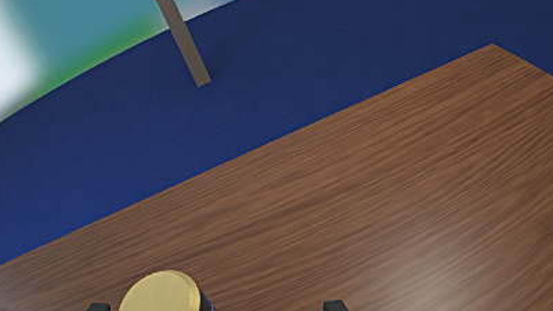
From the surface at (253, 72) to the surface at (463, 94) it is 225.1 centimetres.
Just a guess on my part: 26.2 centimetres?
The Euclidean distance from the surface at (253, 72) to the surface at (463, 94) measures 225.1 centimetres.
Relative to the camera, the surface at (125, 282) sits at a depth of 37.9 centimetres.
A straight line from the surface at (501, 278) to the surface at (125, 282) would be 37.6 centimetres long.
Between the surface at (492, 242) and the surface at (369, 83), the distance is 189.3 centimetres.
